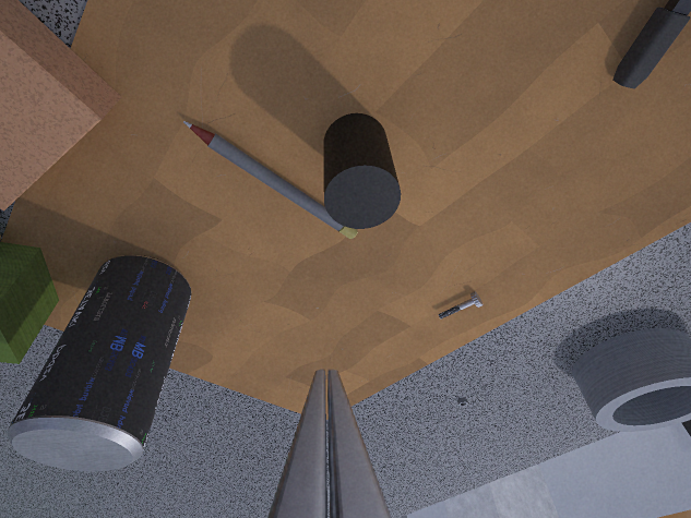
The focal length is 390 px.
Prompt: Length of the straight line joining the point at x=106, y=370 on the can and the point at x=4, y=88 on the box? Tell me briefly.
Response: They're about 14.1 cm apart.

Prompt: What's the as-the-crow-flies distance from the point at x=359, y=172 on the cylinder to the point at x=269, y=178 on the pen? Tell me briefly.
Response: About 7.3 cm.

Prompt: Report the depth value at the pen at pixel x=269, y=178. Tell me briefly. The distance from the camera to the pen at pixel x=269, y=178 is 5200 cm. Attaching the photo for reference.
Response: I think there's been a mix-up: it looks like 22.5 cm, not 5200 cm.

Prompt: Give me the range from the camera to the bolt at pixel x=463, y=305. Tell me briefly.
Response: The bolt at pixel x=463, y=305 sits about 31.4 cm away.

